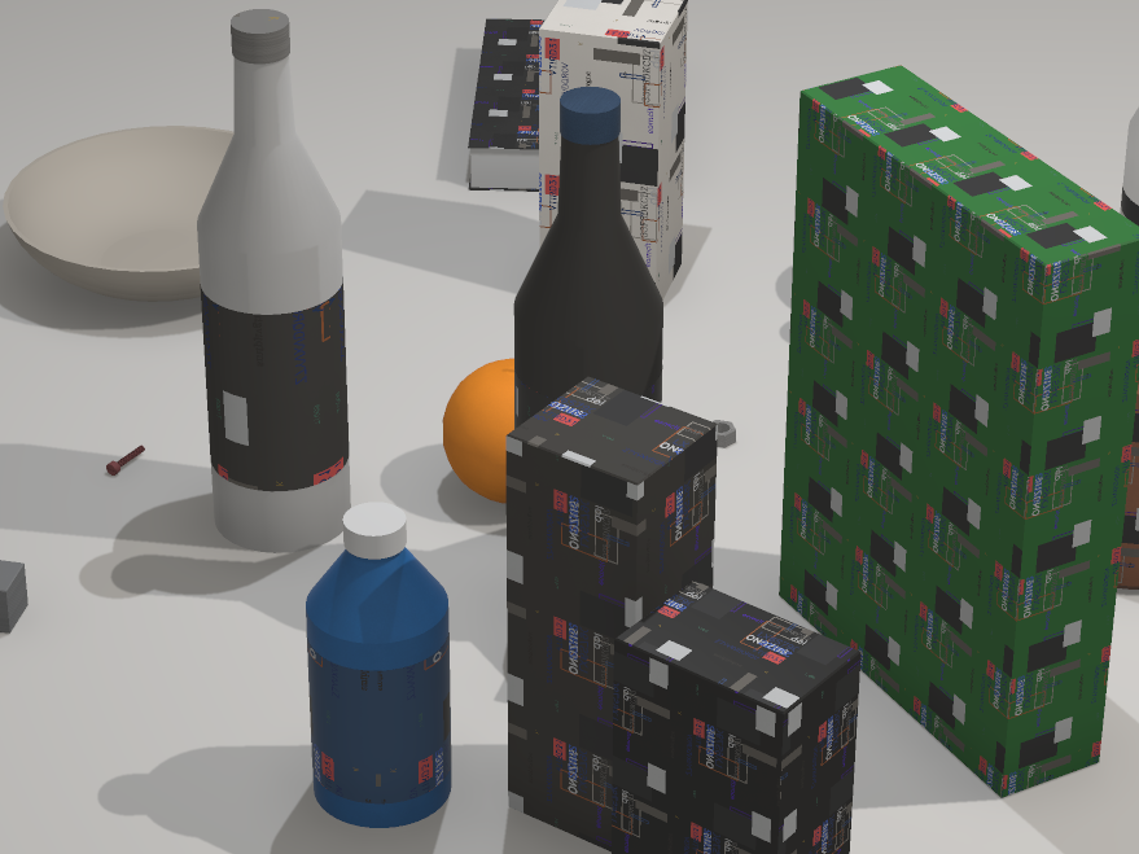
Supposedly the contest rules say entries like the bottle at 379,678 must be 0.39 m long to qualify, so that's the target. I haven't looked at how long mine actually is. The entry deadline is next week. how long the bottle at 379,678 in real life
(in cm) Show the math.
Distance from the camera ≈ 172.1 cm
Endpoints: (373, 502), (385, 827)
Size in the image = √((385 - 373)² + (827 - 502)²) = 325 px
Focal length ≈ 3570 px
Actual size = distance from the camera · size in the image / focal length = 172.1 · 325 / 3570 = 15.7 cm
